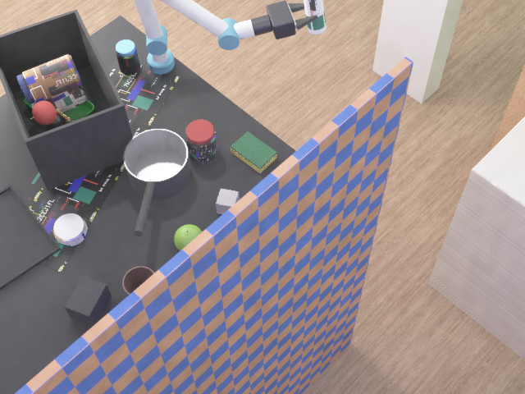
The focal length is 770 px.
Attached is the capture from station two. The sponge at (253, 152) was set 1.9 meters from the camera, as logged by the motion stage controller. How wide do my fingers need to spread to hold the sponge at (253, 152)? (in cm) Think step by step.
Distance from the camera ≈ 190.0 cm (your figure)
Endpoints: (245, 162), (261, 141)
Span in pixels = √((261 − 245)² + (162 − 141)²) = 26 px
Real span = distance from the camera × span in pixels ÷ focal length = 190.0 × 26 ÷ 770 = 6.4 cm
